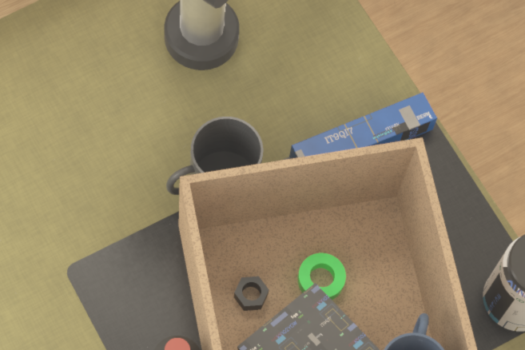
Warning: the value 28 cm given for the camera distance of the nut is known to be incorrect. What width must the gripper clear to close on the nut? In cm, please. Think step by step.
Depth: about 190.1 cm
Edge pixels: (237, 286), (265, 300)
Size in pixels = sqrt((265 - 237)^2 + (300 - 286)^2) = 31 px
Focal length: about 1500 px
True size = depth * size in pixels / focal length = 190.1 * 31 / 1500 = 3.9 cm
